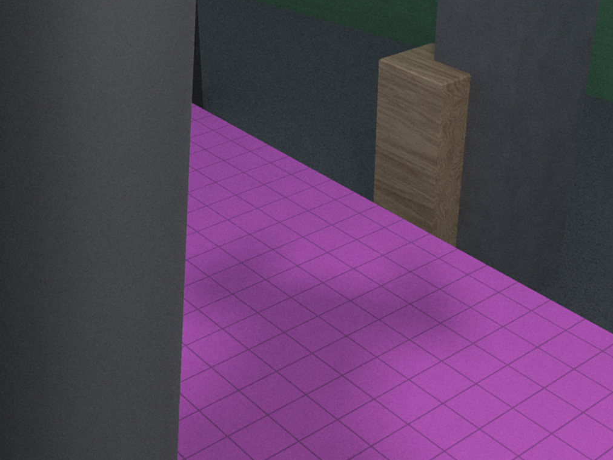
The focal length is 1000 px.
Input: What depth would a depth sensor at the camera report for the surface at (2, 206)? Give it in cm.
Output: 24.3 cm
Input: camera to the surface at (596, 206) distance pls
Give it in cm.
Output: 288.8 cm
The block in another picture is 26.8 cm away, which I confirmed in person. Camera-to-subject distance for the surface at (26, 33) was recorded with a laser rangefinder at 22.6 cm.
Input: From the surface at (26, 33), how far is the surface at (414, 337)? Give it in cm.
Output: 59.4 cm
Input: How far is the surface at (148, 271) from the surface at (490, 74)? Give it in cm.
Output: 199.6 cm
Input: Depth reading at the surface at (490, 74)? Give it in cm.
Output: 217.3 cm
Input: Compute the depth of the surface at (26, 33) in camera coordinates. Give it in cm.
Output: 22.6 cm
